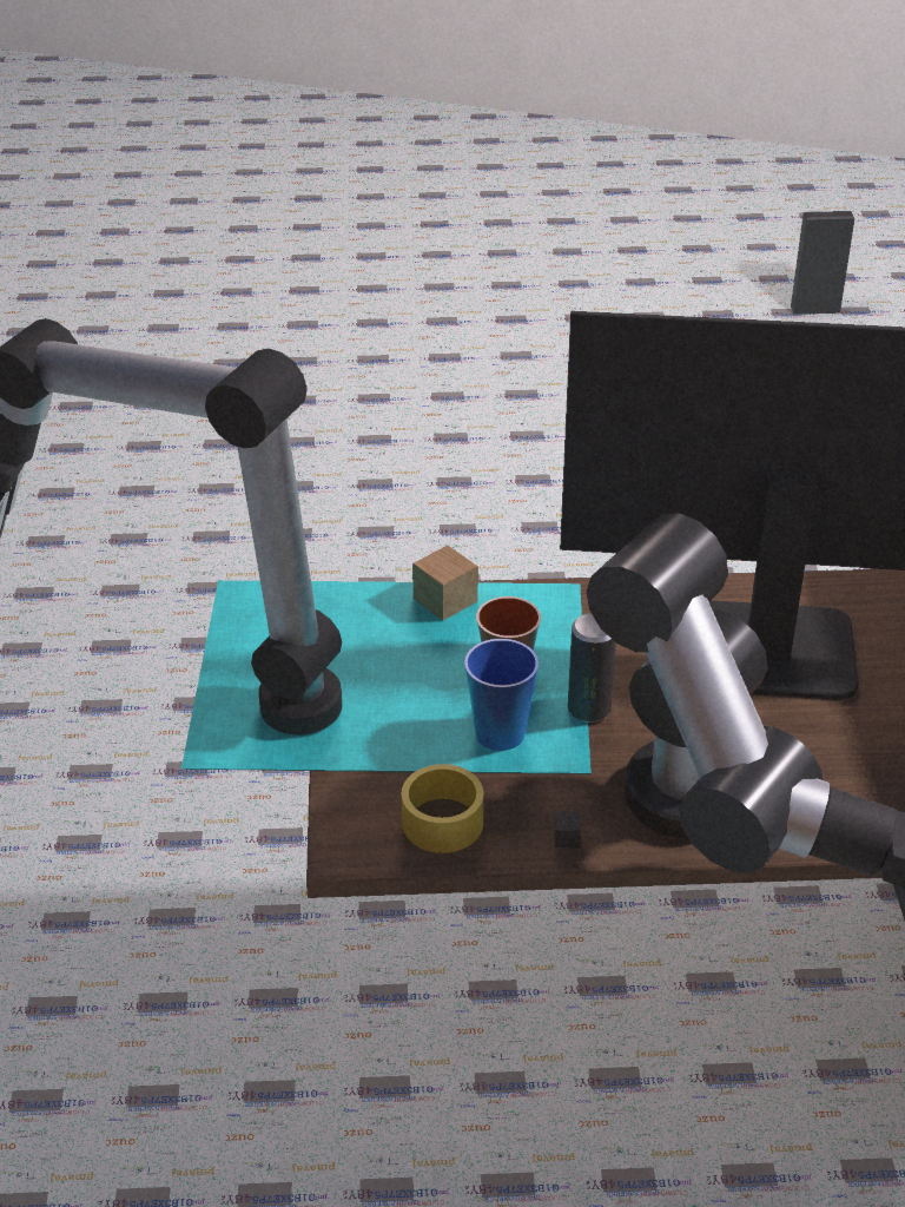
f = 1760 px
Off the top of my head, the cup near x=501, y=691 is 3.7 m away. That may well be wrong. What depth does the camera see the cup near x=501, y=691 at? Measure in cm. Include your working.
True size ≈ 7.2 cm
Endpoints: (469, 694), (532, 694)
Apparent size = 532 - 469 = 63 px
Distance from the camera = focal length * true size / apparent size = 1760 * 7.2 / 63 = 201.1 cm
